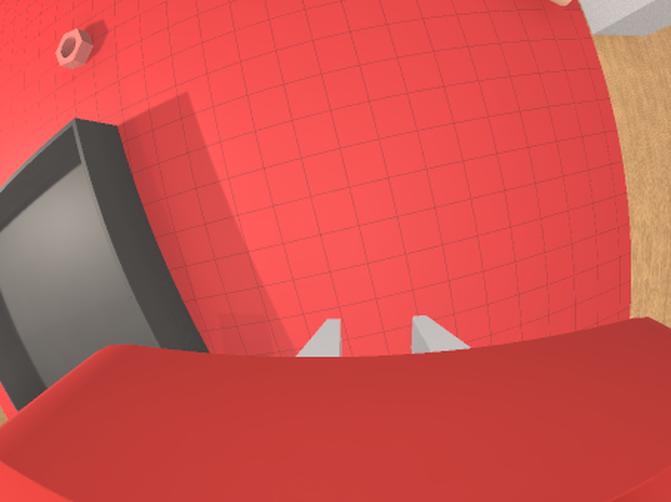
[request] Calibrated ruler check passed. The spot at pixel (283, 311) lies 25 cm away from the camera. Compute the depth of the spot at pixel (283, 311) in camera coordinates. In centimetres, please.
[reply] 25 cm
